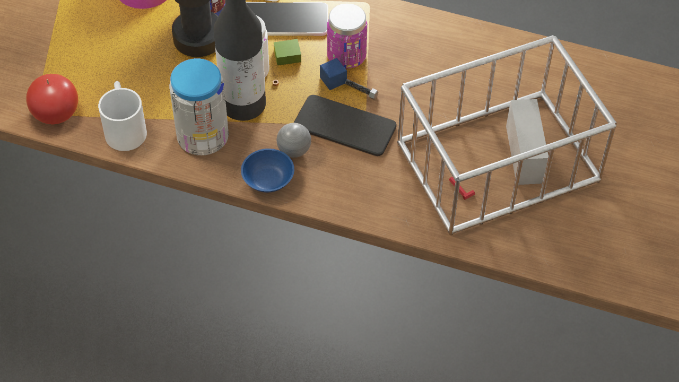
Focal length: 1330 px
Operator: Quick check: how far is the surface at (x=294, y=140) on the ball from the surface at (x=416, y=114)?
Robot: 0.21 m or so.
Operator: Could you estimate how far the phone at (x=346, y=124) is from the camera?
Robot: Looks like 2.21 m.
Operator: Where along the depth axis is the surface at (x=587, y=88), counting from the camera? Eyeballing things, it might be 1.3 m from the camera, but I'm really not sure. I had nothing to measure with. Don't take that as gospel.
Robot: Maybe 2.08 m.
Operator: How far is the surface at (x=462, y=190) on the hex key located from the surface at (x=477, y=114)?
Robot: Around 0.16 m.
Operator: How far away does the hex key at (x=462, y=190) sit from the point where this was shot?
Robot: About 2.13 m.
